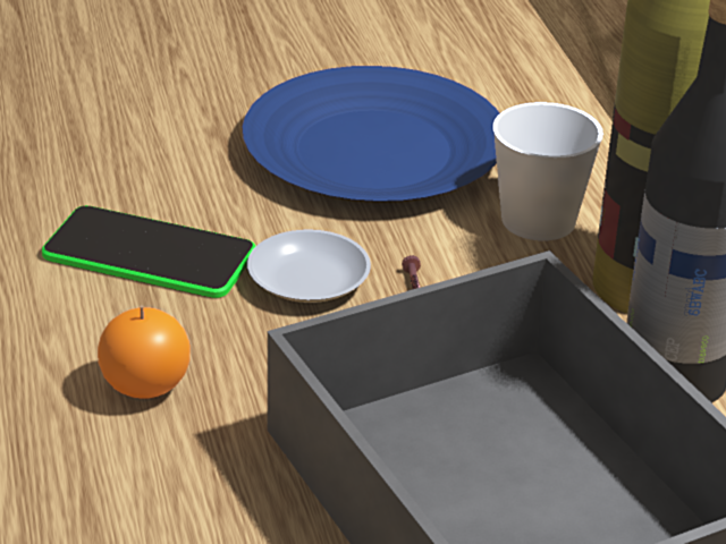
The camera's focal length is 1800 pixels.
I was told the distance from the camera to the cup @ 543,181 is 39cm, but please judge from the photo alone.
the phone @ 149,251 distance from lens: 137.5cm
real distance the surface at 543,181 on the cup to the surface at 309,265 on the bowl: 19cm
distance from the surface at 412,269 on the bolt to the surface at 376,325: 16.6cm
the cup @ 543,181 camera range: 137.6cm
